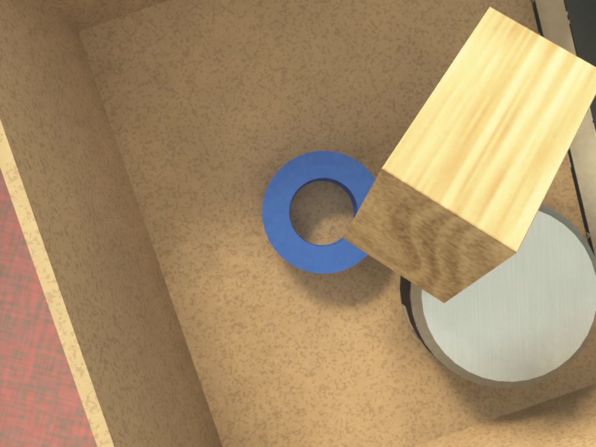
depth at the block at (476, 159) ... 182 mm.
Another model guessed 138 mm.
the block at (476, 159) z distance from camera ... 182 mm.
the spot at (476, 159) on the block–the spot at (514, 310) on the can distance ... 95 mm.
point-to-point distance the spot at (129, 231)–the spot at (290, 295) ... 84 mm.
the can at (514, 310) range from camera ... 247 mm.
